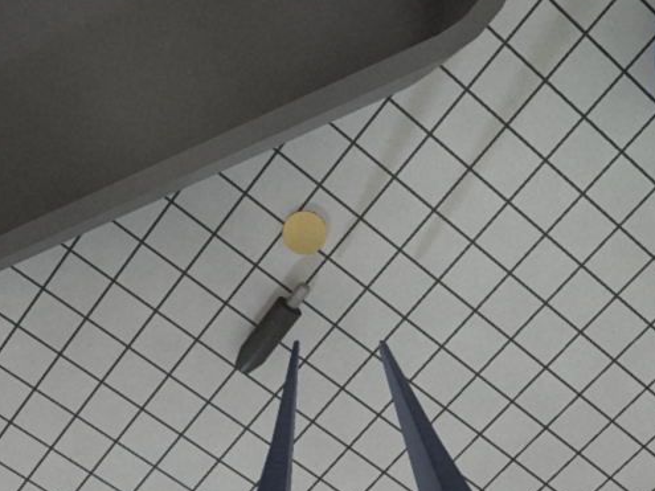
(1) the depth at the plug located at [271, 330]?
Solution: Relative to the camera, the plug located at [271, 330] sits at a depth of 16.7 centimeters.
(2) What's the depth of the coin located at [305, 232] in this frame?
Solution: The camera sees the coin located at [305, 232] at a depth of 16.9 centimeters.
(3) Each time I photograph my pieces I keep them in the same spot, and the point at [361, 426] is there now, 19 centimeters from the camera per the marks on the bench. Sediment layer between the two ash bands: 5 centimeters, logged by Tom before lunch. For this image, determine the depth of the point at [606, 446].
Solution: The camera is separated from the point at [606, 446] by 19.3 centimeters.
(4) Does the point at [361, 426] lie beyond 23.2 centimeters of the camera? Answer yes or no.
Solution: No
